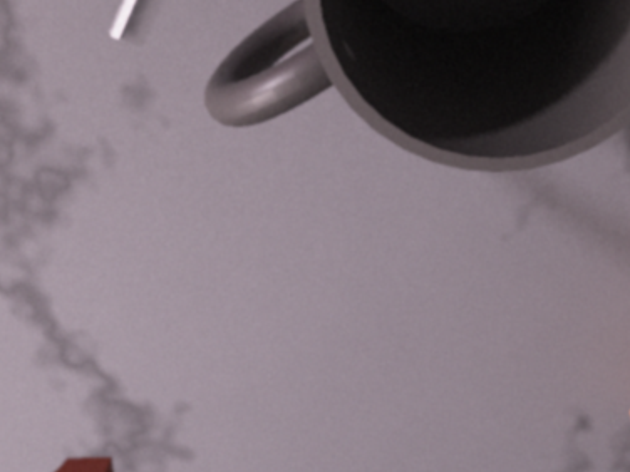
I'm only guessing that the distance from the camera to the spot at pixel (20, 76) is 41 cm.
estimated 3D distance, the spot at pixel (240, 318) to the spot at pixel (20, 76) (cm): 10
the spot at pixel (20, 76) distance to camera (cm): 34
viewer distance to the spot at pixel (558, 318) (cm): 36
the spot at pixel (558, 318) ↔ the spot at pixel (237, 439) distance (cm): 11
